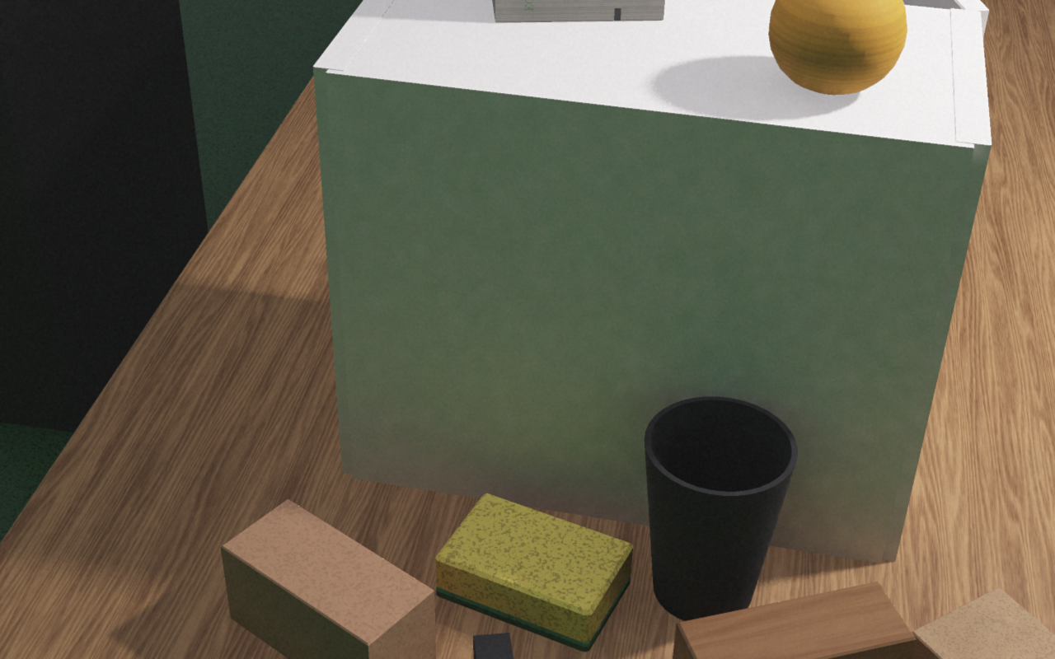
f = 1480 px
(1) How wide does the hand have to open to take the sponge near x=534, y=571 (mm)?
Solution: 63
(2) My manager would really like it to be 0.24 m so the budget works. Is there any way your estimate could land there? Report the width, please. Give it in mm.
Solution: 63
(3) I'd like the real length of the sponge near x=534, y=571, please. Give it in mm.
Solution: 95
